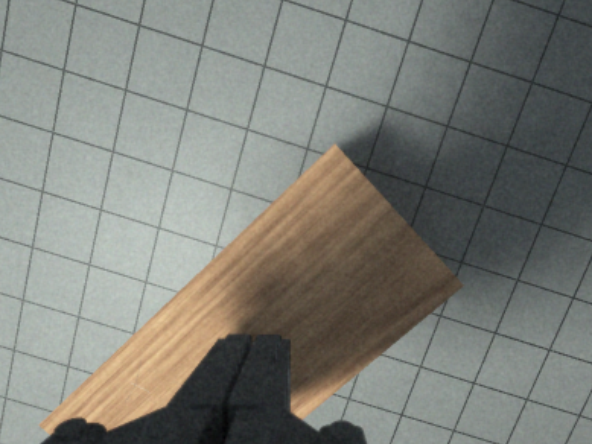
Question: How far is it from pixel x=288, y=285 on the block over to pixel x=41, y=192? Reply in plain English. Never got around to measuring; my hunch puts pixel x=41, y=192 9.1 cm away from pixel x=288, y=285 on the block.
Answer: Roughly 10.3 cm in a straight line.

